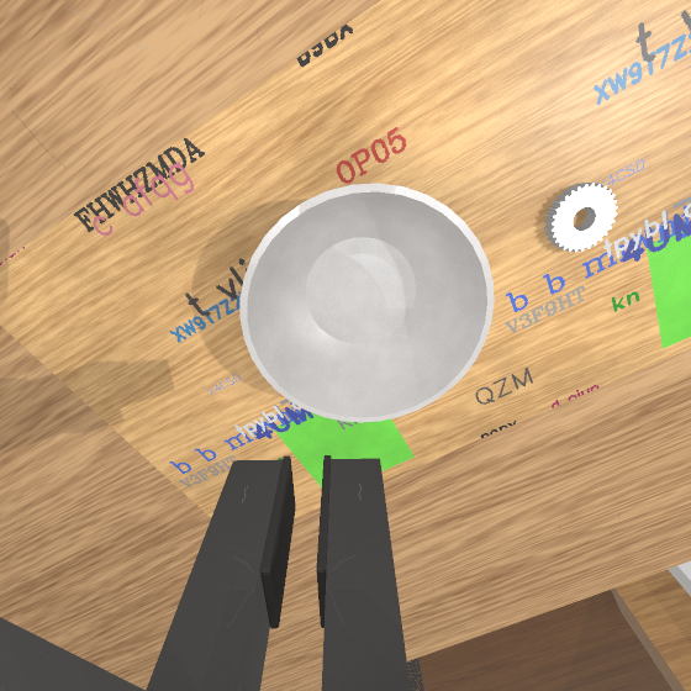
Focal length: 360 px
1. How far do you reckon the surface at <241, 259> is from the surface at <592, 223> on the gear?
180 millimeters
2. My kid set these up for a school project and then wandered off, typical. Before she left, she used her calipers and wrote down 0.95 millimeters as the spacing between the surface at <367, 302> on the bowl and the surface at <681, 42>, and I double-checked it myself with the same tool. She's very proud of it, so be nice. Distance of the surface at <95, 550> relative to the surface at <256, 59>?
348 millimeters
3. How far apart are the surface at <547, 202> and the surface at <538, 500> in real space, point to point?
223 millimeters
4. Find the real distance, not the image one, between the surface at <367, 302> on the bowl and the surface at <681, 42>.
I think there's been a mix-up: it looks like 177 millimeters, not 0.95 millimeters.
